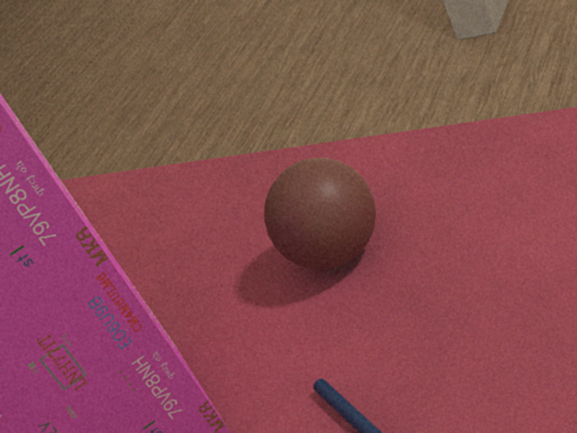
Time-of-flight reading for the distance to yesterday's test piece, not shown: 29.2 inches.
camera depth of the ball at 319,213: 14.5 inches
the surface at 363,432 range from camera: 12.4 inches
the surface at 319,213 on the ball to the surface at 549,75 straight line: 77.2 inches
